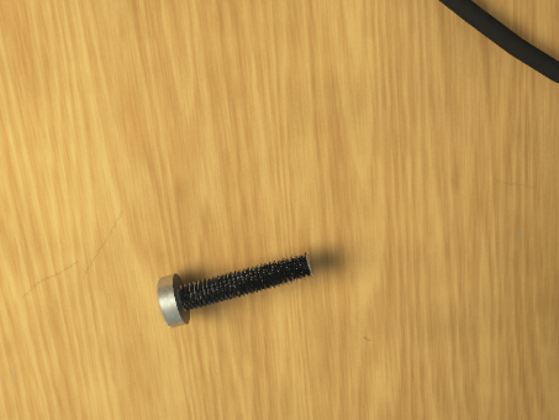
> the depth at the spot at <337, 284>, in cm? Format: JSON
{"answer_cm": 22.3}
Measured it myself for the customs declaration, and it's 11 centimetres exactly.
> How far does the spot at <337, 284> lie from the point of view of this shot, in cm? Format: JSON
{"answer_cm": 11}
